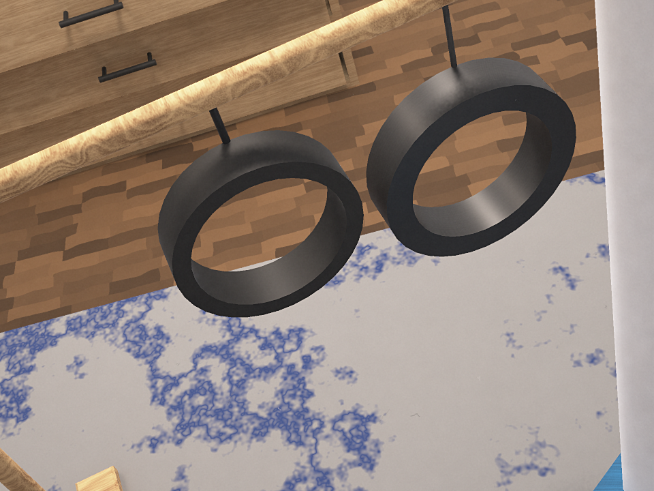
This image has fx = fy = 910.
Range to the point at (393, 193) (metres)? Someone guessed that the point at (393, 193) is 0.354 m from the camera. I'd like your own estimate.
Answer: 0.426 m.
